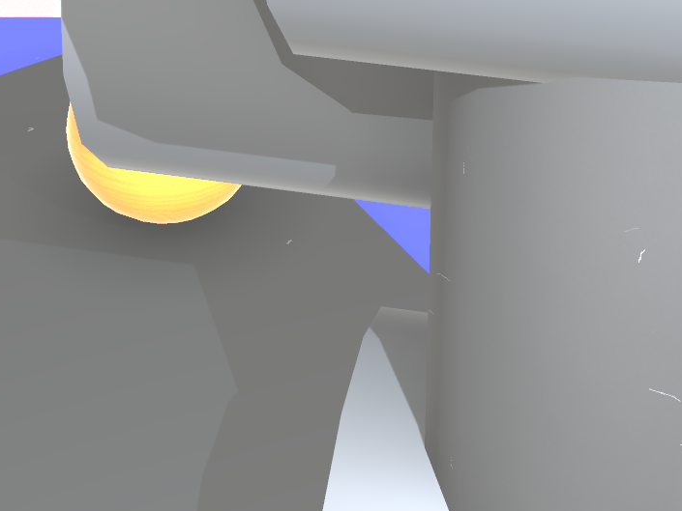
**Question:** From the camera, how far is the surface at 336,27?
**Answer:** I'd say 26.4 cm.

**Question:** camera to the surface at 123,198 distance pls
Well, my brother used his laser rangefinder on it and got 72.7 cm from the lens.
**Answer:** The camera is 72.7 cm from the surface at 123,198.

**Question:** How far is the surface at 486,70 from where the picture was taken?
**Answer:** 27.4 cm from the camera.

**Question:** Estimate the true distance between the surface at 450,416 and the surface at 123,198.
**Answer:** Straight line: 39.2 cm.

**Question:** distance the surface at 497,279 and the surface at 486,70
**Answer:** It comes to 5.1 cm.

